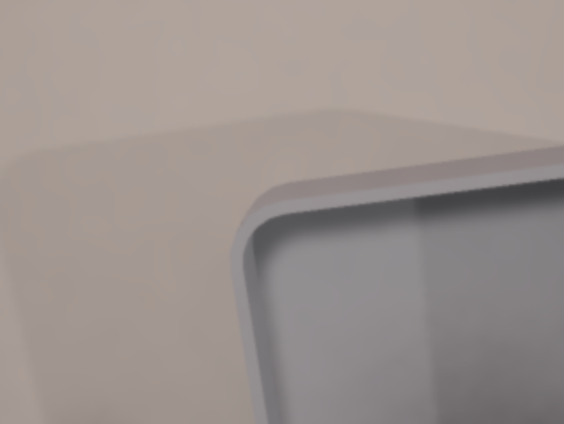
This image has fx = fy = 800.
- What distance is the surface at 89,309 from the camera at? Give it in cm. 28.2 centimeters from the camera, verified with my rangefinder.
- That's given as 28.2 centimeters.
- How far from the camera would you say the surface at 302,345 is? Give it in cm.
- The depth is 27.6 centimeters.
